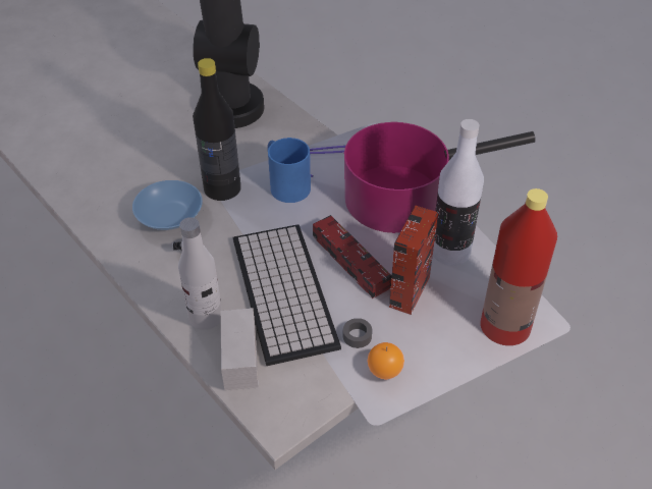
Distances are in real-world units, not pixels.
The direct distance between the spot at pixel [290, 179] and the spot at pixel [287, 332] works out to 0.3 m.
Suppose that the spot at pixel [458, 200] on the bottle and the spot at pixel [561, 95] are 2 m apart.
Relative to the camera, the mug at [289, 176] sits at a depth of 1.6 m.
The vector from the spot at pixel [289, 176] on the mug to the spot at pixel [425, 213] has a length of 0.3 m.
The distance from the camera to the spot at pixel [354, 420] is 2.3 m.
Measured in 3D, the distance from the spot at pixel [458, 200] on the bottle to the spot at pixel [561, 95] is 2 m.
